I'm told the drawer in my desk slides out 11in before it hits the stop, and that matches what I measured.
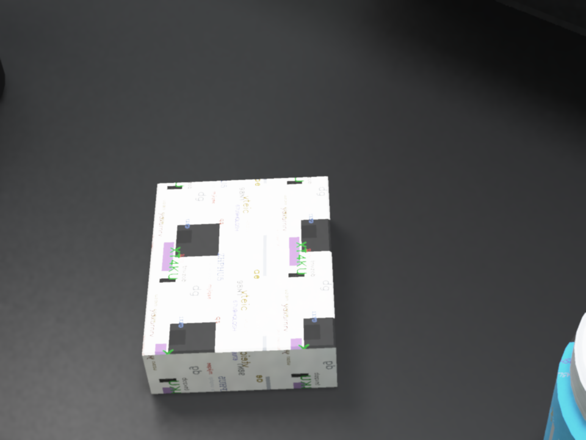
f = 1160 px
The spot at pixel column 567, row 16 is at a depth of 23.1in.
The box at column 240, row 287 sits 18in from the camera.
